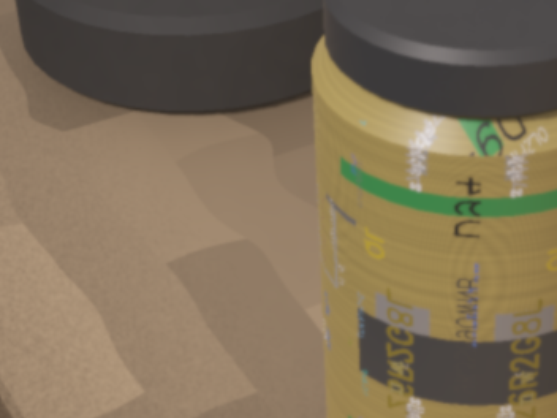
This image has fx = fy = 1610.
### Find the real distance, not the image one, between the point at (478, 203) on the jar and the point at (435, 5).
0.039 m

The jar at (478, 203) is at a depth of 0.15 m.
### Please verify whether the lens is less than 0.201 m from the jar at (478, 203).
yep

